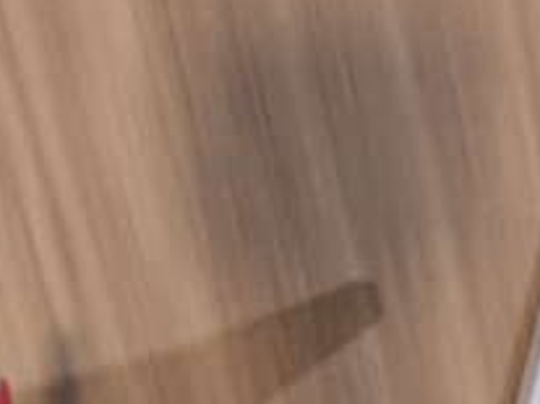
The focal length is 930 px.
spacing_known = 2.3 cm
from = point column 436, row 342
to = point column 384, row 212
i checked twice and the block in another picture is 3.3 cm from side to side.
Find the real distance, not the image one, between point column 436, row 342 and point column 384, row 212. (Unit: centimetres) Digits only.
2.3
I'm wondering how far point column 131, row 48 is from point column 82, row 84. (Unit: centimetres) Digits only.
0.9
